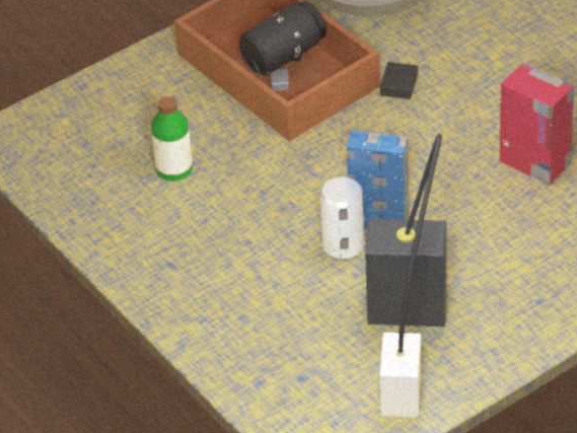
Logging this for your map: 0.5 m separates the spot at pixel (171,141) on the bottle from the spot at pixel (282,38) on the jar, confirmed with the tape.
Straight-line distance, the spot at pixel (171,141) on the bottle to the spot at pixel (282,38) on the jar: 0.5 m.
